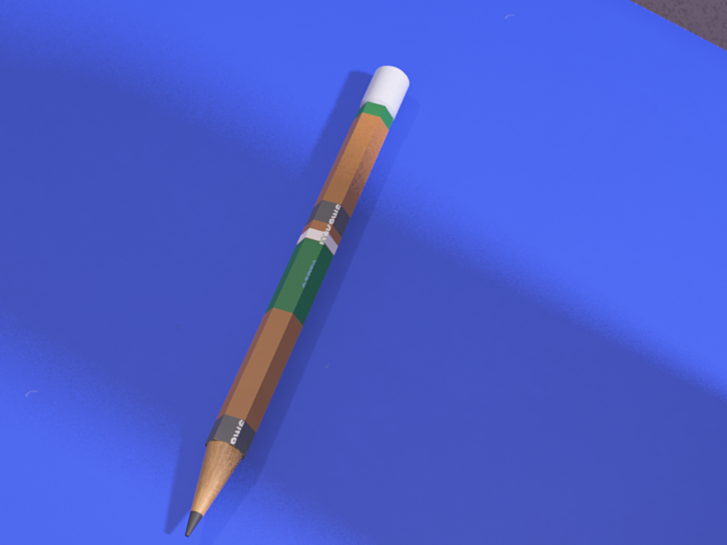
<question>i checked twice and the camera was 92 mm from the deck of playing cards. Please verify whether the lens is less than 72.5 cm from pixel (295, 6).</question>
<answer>yes</answer>
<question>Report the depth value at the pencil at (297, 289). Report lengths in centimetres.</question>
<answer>Somewhere near 34.6 cm.</answer>
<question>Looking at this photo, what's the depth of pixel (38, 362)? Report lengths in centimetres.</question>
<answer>34.4 cm, roughly.</answer>
